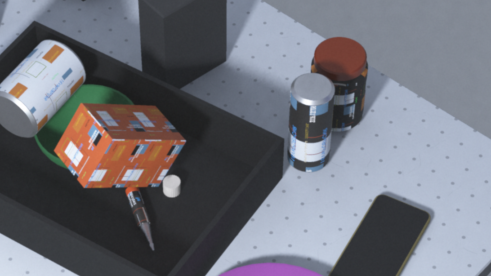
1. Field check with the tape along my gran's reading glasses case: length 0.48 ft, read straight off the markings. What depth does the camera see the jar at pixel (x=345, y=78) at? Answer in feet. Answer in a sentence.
That's 6.2 ft.
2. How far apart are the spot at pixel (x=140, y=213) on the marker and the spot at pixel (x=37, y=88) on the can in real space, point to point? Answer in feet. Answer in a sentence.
It comes to 0.6 ft.
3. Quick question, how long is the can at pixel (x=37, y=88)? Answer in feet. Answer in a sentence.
That's around 0.4 ft.
